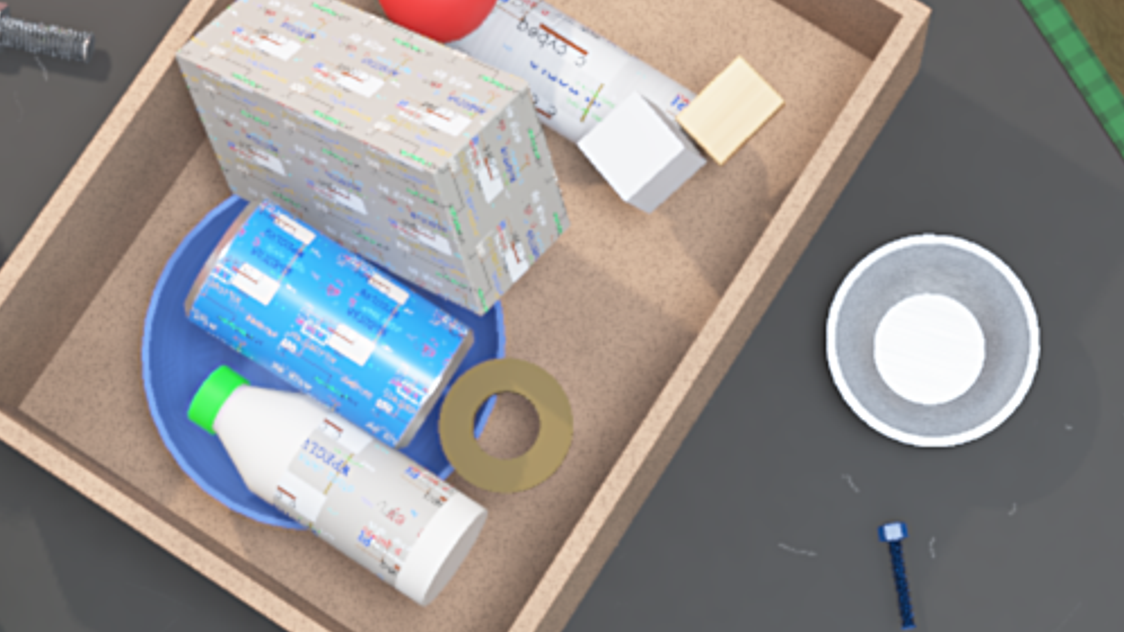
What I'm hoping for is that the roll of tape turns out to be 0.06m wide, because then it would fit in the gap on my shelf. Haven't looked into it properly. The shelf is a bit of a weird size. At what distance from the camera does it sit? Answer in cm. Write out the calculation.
True size ≈ 6.1 cm
Endpoints: (441, 426), (572, 426)
Size in pixels = 572 − 441 = 131 px
Focal length ≈ 2720 px
Distance from the camera = focal length × true size ÷ size in pixels = 2720 × 6.1 ÷ 131 = 126.7 cm
